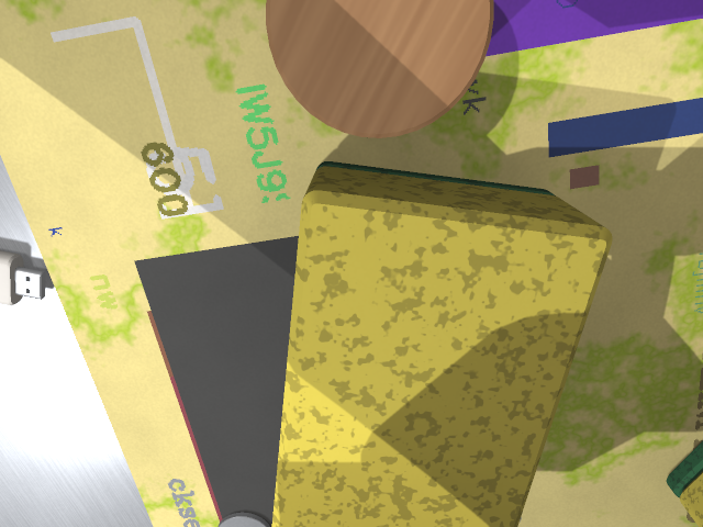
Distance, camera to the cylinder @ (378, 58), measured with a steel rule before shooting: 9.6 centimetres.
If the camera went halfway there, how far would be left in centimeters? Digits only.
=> 4.8
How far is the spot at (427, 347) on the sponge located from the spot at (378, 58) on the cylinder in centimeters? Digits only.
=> 6.4
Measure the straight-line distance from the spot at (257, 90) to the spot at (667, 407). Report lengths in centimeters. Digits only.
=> 16.7
